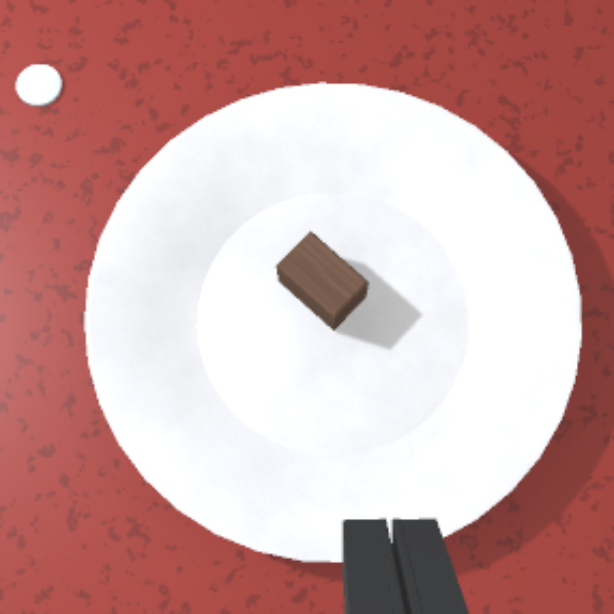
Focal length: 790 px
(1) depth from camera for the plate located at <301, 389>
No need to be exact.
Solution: About 41 cm.
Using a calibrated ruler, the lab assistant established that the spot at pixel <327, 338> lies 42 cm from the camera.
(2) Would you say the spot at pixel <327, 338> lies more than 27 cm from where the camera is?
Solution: Yes.
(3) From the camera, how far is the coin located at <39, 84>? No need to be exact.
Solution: About 47 cm.
